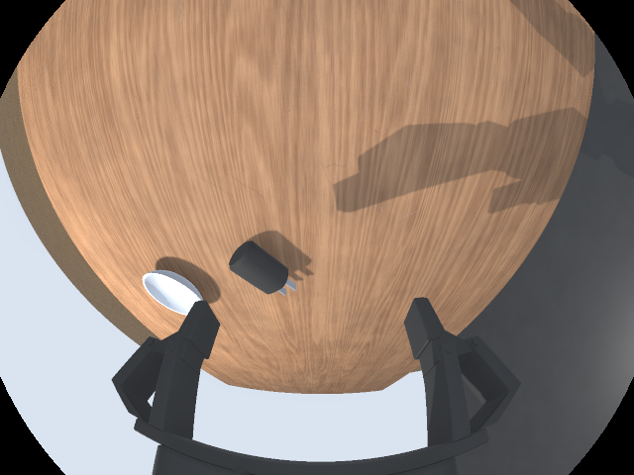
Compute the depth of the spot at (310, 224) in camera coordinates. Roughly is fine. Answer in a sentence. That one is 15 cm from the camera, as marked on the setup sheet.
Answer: The range from the camera to the spot at (310, 224) is 15 cm.
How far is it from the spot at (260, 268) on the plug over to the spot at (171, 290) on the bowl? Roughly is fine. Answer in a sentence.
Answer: A string stretched from the spot at (260, 268) on the plug to the spot at (171, 290) on the bowl would measure 15 cm.
